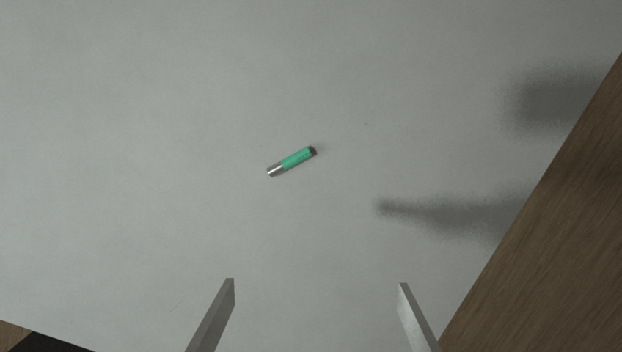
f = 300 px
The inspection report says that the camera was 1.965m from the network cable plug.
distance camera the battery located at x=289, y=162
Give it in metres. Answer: around 0.272m
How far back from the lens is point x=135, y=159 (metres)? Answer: around 0.284m
